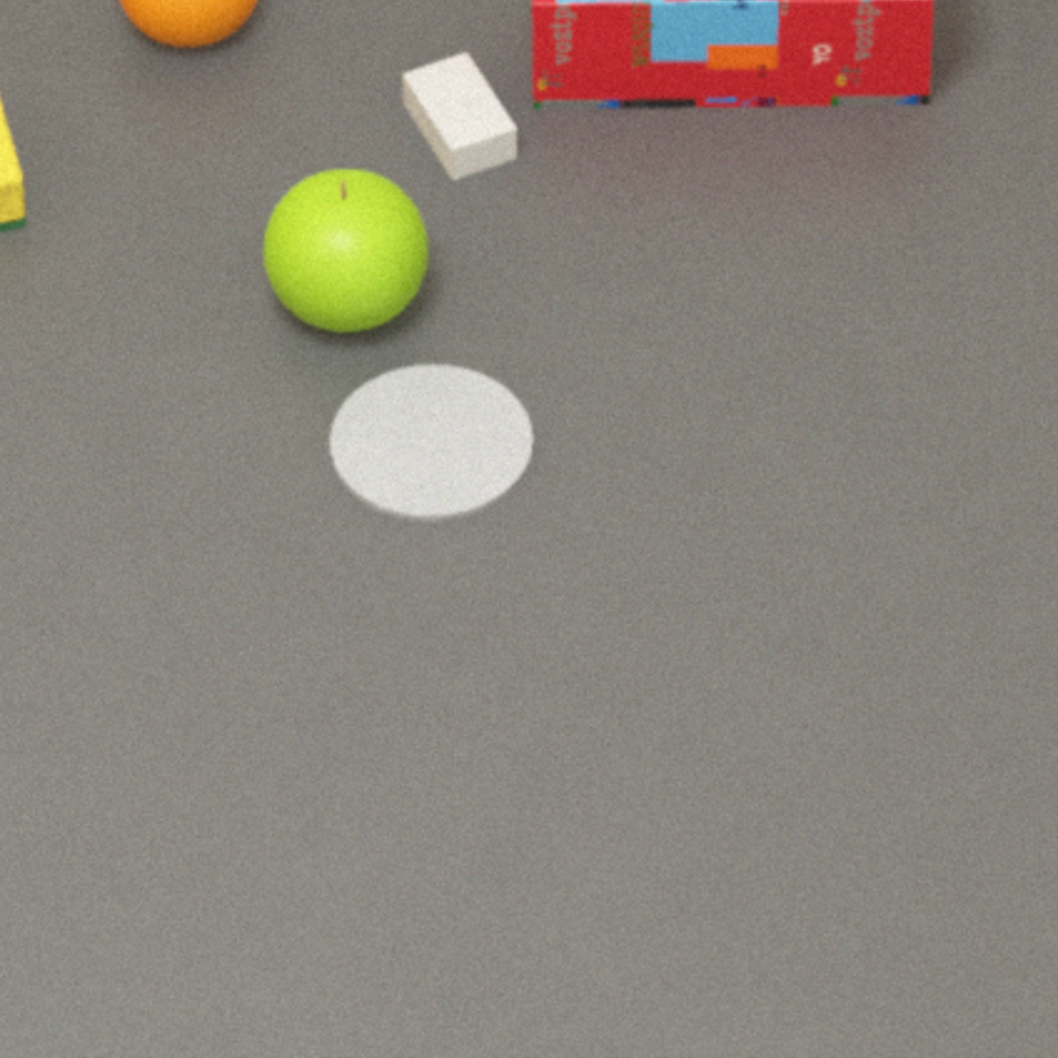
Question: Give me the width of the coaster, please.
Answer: 9cm.

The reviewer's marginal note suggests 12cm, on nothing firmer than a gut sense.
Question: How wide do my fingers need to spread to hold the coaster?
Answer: 9cm.

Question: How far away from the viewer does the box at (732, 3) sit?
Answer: 336cm.

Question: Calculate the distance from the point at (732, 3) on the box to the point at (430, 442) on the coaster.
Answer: 28cm.

